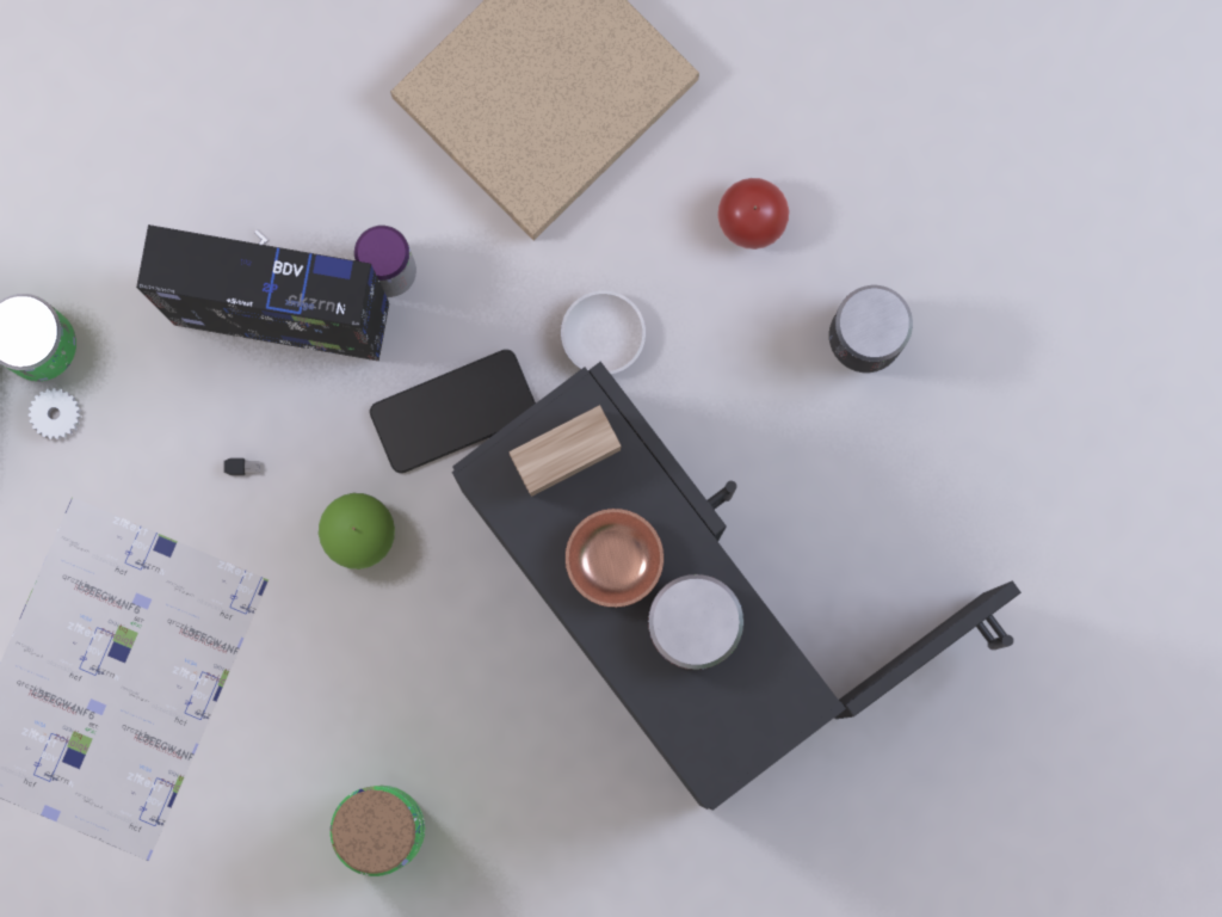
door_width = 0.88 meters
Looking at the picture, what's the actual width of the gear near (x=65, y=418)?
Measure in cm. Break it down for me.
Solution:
Distance from the camera ≈ 349.9 cm
Edge pixels: (30, 414), (78, 414)
Size in the image = 78 − 30 = 48 px
Focal length ≈ 3580 px
Physical size = distance from the camera × size in the image / focal length = 349.9 × 48 / 3580 = 4.7 cm
